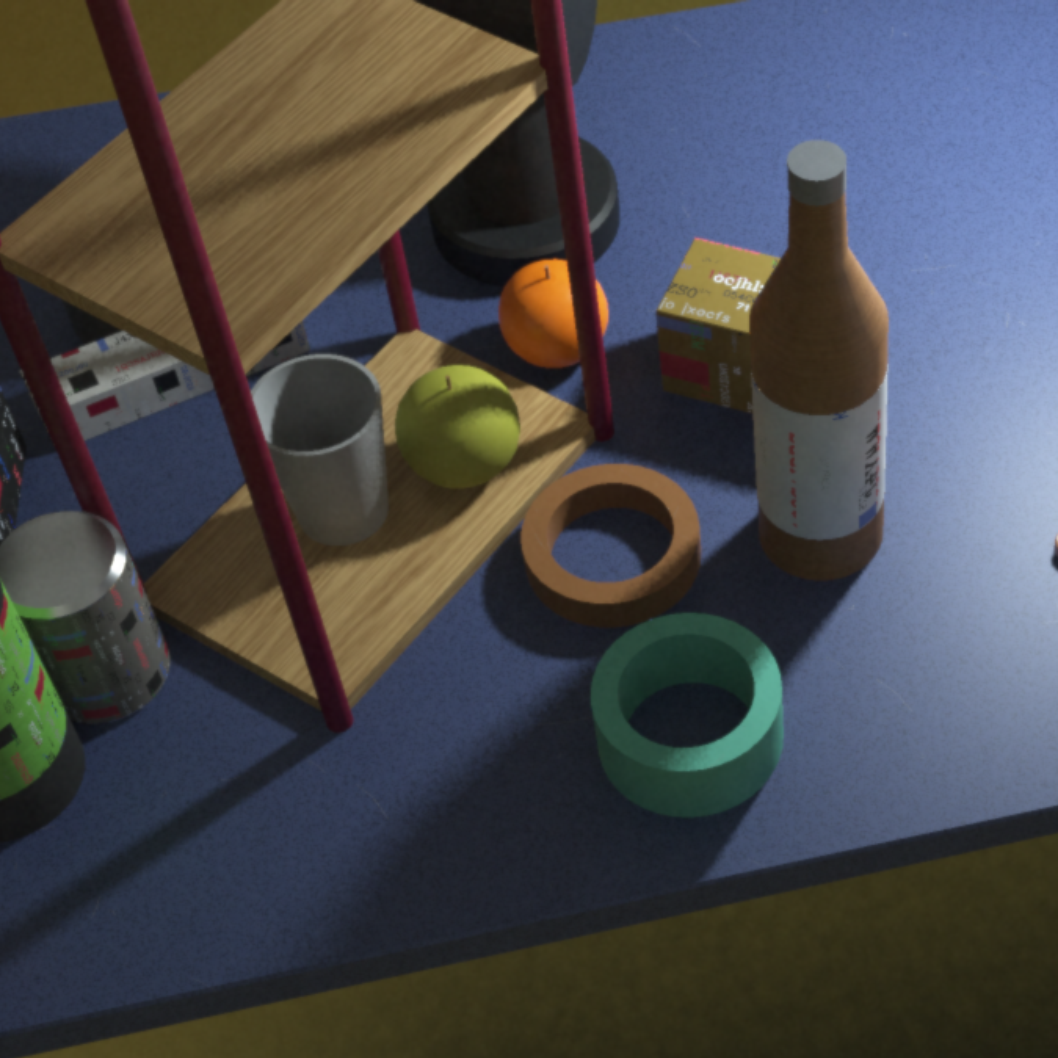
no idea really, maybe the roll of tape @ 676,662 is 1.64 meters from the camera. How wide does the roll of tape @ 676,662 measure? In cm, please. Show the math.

Depth ≈ 122.1 cm
Edge pixels: (595, 719), (781, 710)
Apparent size = √((781 - 595)² + (719 - 710)²) = 186 px
Focal length ≈ 2230 px
Physical size = depth · apparent size / focal length = 122.1 · 186 / 2230 = 10.2 cm
